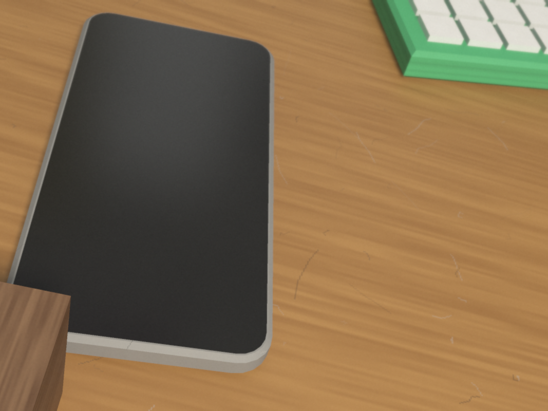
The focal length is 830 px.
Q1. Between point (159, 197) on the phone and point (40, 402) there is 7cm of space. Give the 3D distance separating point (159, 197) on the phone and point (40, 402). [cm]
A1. 7

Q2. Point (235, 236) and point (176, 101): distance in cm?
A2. 4.7

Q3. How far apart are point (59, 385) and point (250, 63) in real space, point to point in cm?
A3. 11.6

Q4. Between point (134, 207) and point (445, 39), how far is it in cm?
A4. 12.2

